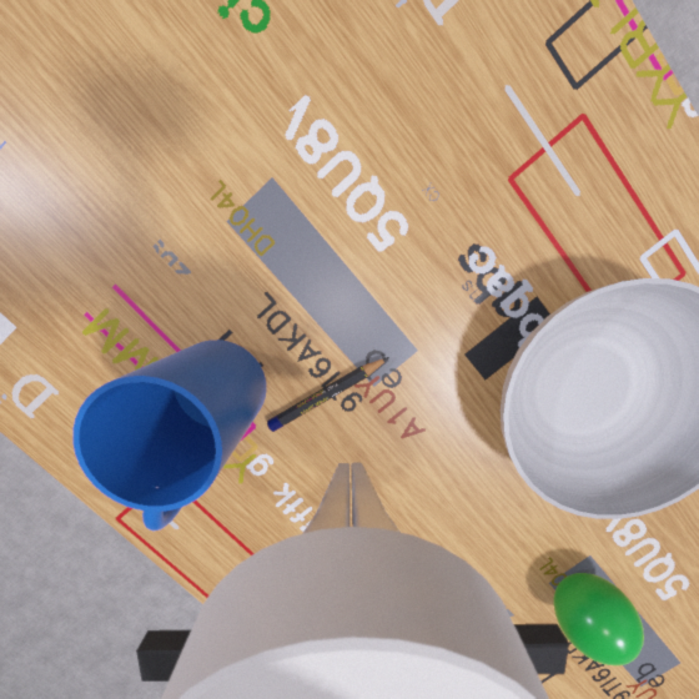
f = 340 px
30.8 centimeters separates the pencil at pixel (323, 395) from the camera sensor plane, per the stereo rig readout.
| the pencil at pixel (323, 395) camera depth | 30.8 centimeters |
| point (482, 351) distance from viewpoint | 31.4 centimeters |
